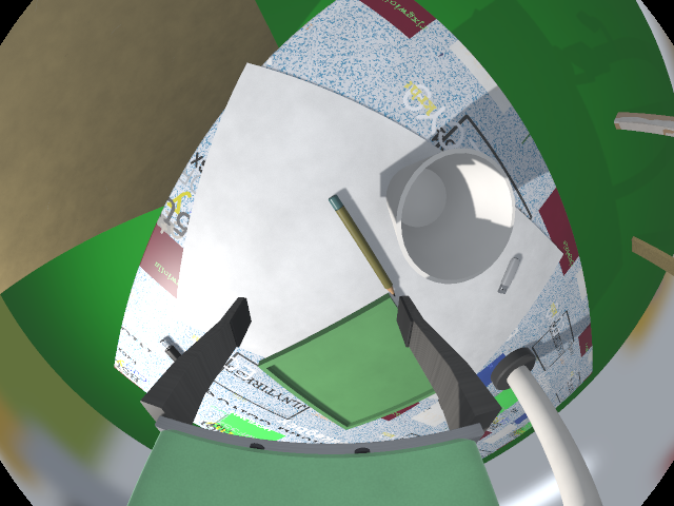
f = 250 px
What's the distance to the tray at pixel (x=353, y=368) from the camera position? It's about 29.5 centimeters away.
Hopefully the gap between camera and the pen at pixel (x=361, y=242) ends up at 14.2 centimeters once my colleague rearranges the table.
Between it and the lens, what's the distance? About 22.5 centimeters.
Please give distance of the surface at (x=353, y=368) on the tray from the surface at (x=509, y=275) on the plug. ~22.8 centimeters
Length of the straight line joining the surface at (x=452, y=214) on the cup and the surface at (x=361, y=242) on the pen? ~8.8 centimeters
